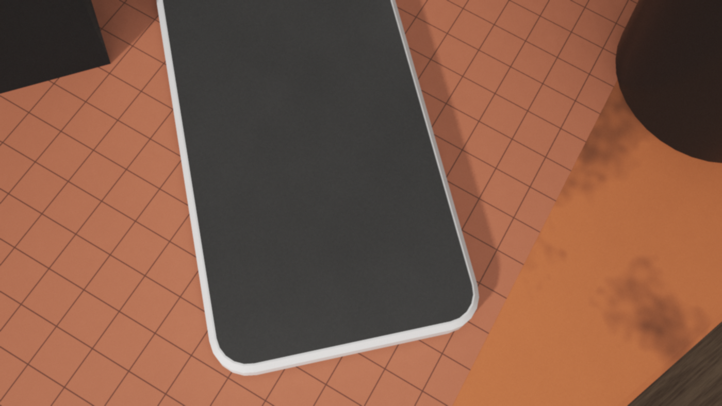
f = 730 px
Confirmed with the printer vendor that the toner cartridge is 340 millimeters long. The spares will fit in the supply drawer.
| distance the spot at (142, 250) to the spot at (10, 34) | 67 millimeters |
